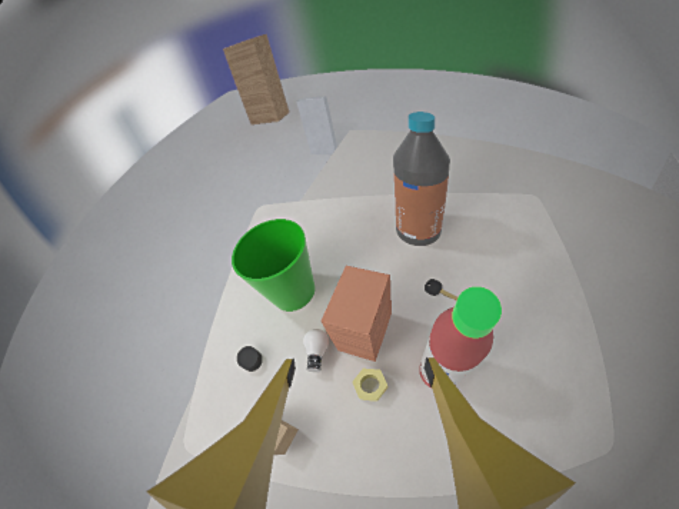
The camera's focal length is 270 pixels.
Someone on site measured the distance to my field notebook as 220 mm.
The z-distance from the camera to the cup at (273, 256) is 348 mm.
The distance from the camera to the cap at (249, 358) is 291 mm.
